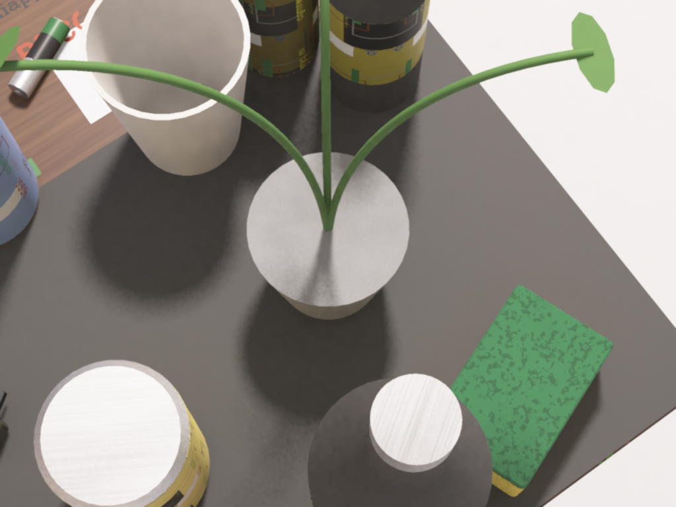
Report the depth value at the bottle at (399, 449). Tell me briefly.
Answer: 42.7 centimeters or so.
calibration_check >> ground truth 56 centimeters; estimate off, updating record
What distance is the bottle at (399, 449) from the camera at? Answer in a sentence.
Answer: The depth is 56 centimeters.
